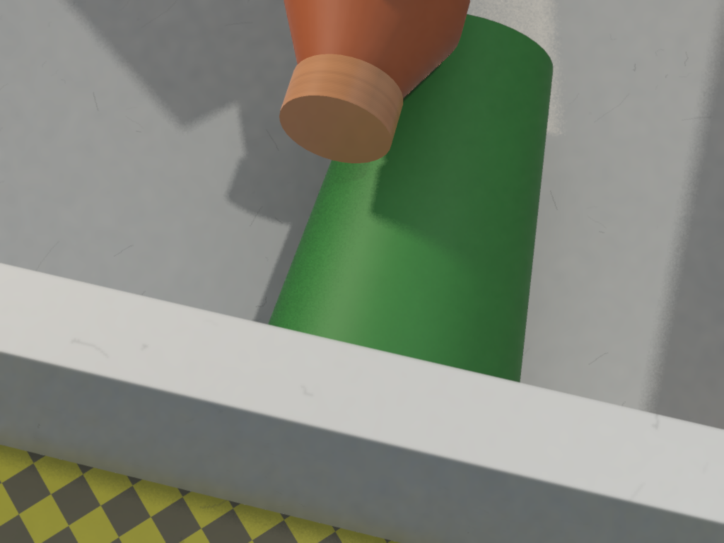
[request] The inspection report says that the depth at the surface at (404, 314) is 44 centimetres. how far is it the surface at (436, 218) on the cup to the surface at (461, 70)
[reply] 6 centimetres.
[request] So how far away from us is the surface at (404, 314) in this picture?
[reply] 44 centimetres.
